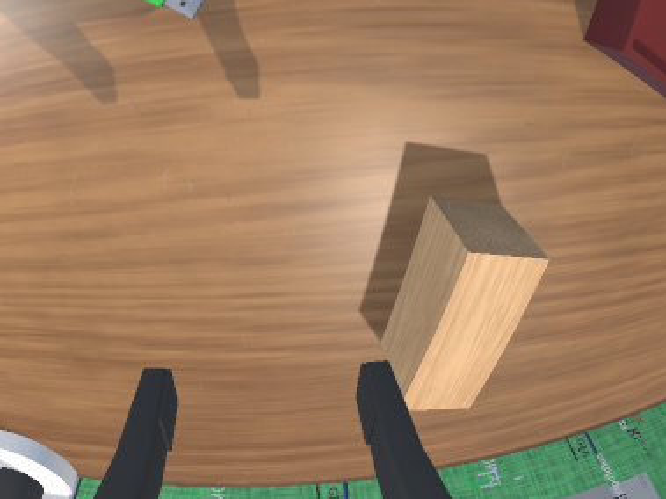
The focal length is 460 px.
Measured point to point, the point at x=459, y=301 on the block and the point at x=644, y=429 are 19 inches apart.
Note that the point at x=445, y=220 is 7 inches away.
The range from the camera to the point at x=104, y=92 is 6 inches.
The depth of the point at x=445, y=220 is 7 inches.
